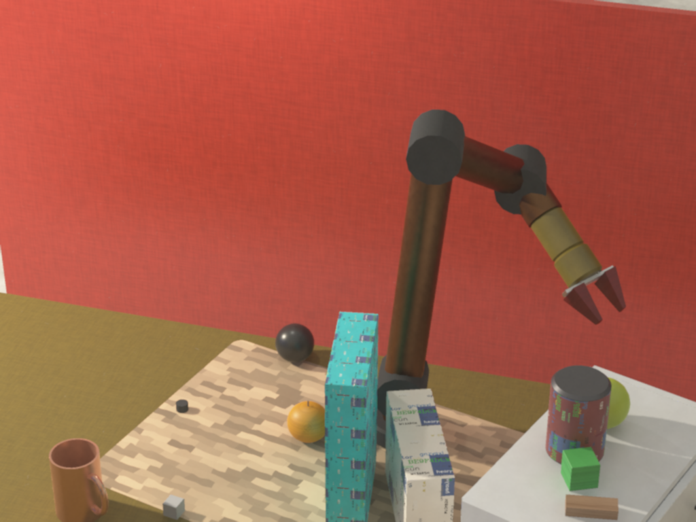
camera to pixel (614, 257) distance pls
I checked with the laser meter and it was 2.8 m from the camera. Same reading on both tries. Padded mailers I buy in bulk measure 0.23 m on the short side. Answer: 2.8 m
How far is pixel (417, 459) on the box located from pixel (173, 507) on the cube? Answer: 0.4 m
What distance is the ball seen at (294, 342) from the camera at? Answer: 2.74 m
